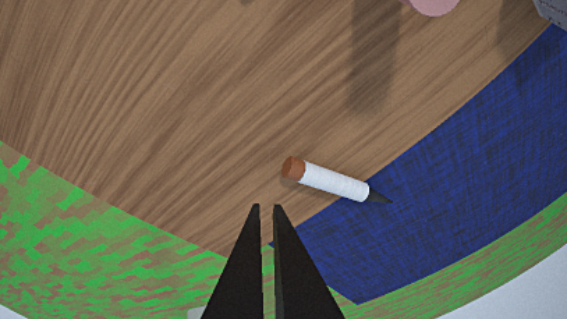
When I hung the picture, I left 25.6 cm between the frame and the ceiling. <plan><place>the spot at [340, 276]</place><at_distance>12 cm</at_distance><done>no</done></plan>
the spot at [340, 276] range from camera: 38.8 cm
